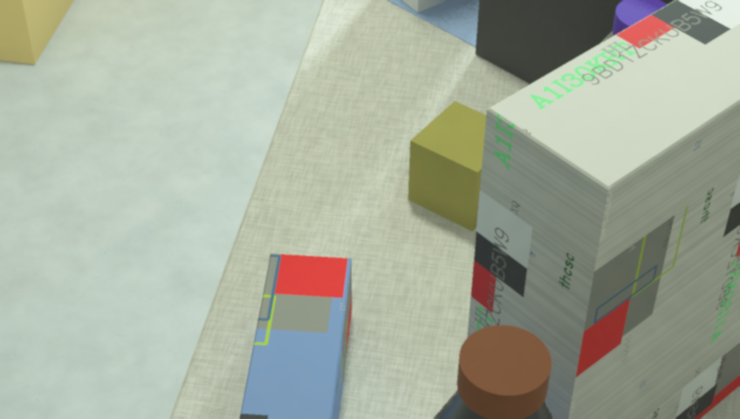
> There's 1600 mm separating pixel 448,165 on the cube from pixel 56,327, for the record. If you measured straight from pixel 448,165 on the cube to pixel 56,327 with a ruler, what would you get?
1600 mm
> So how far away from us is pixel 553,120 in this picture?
614 mm
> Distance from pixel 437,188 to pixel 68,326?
1568 mm
